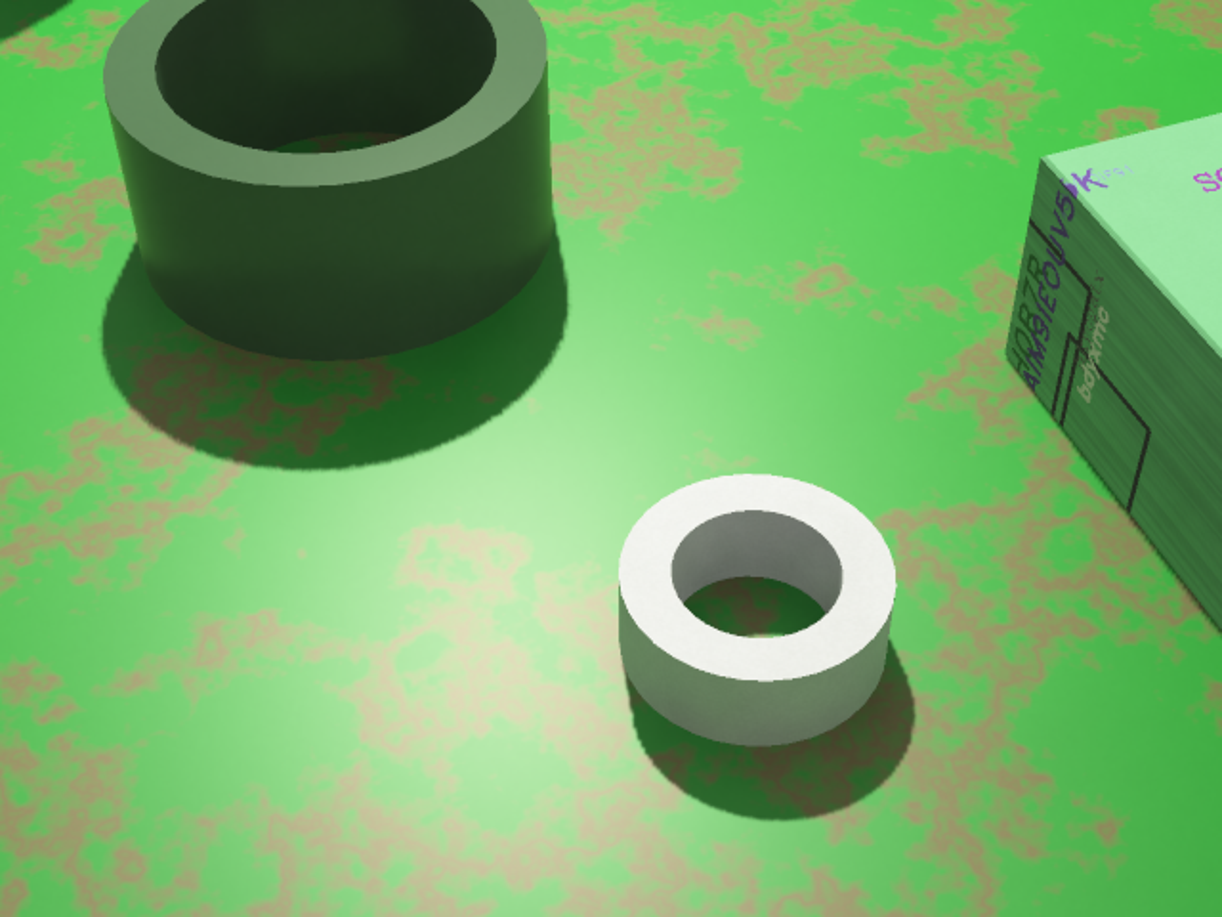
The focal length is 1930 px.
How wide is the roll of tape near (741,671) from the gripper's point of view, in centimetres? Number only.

5

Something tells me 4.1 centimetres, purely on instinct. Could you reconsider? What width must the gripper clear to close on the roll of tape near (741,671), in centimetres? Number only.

5

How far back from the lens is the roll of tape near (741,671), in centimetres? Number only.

34.3

